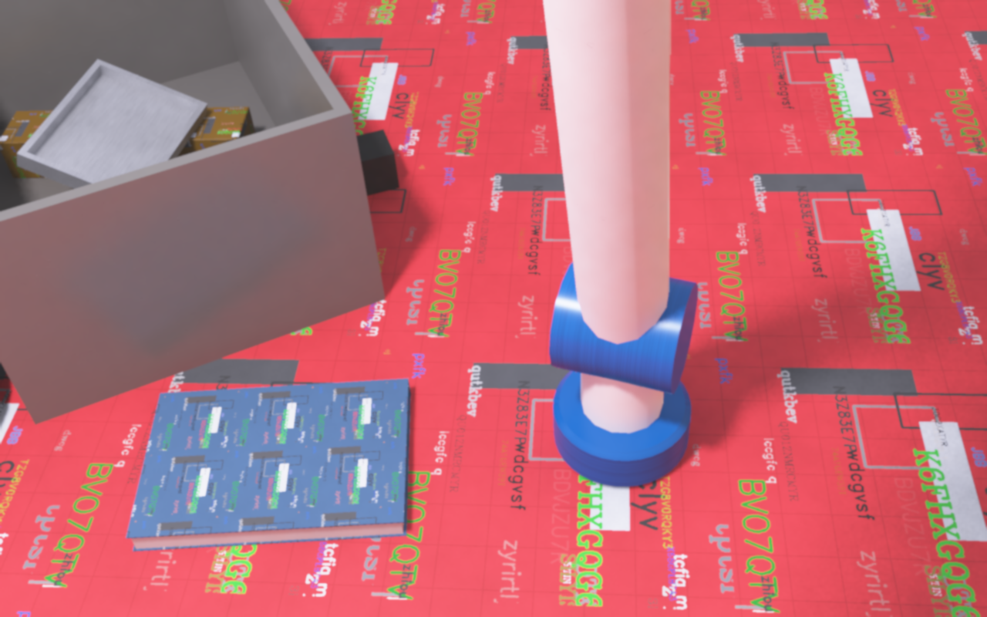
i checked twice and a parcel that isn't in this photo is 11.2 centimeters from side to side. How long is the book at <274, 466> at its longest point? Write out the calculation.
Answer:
Distance from the camera ~ 71.9 cm
Opposite edges: (141, 472), (408, 457)
Size in pixels = sqrt((408 - 141)**2 + (472 - 457)**2) = 267 px
Focal length ~ 1120 px
Actual size = distance from the camera * size in pixels / focal length = 71.9 * 267 / 1120 = 17.1 cm
